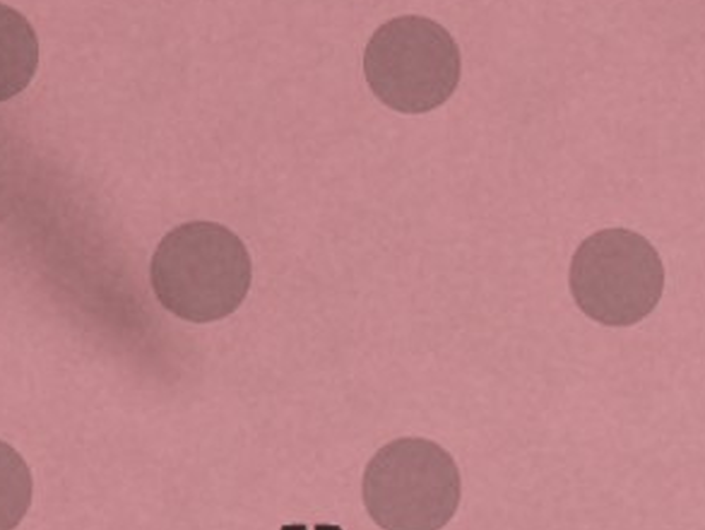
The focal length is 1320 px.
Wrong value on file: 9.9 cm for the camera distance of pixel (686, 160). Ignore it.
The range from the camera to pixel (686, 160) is 15.4 cm.
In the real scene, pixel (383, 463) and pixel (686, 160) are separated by 4.9 cm, point to point.
